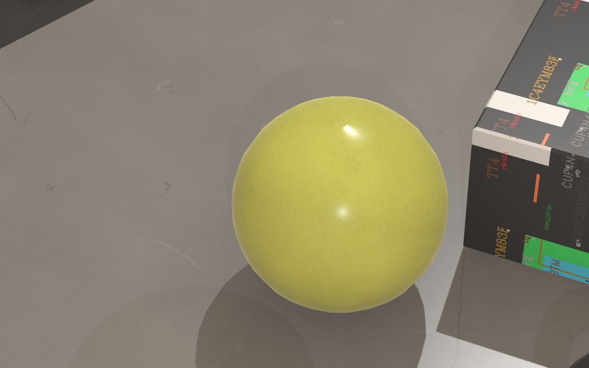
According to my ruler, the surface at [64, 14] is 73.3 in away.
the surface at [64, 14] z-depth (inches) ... 73.3
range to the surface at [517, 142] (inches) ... 19.5
